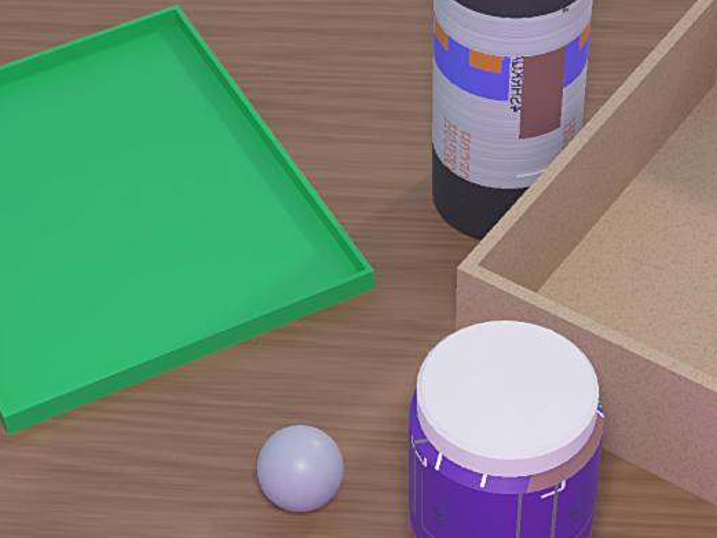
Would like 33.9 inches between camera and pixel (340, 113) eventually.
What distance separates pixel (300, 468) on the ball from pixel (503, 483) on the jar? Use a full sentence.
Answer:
The 3D distance between pixel (300, 468) on the ball and pixel (503, 483) on the jar comes to 5.6 inches.
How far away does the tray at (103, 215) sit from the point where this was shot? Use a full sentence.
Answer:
Measured from the camera, the tray at (103, 215) is 42.4 inches away.
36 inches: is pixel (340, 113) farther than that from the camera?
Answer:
Yes.
